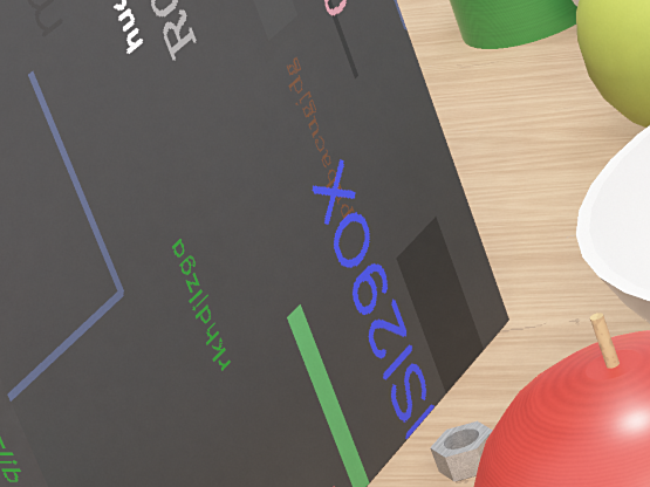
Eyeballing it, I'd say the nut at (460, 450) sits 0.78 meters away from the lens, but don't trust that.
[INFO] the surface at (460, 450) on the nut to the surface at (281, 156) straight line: 0.077 meters.
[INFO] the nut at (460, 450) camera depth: 0.621 meters.
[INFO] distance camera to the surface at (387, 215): 0.646 meters.
